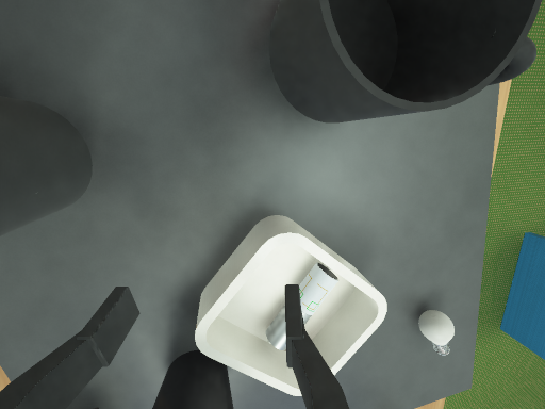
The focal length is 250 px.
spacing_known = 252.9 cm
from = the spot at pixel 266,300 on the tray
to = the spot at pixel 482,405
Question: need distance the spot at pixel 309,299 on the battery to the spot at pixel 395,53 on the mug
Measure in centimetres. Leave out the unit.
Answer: 18.2

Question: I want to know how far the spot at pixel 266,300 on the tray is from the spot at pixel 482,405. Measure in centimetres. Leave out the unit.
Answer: 252.9

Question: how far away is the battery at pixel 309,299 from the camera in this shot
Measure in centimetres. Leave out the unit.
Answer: 18.2

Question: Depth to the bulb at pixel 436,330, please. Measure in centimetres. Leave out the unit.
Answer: 21.6

